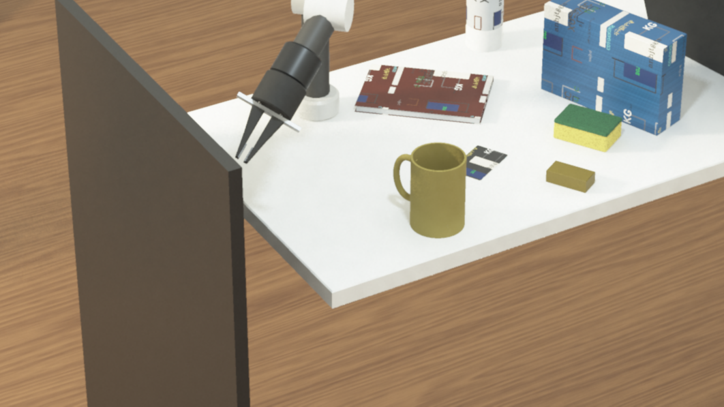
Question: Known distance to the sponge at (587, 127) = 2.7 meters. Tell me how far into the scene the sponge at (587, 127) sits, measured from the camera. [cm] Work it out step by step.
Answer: Depth = 270.0 cm (as stated)
No estimate is needed, so the answer is 270.0 cm.
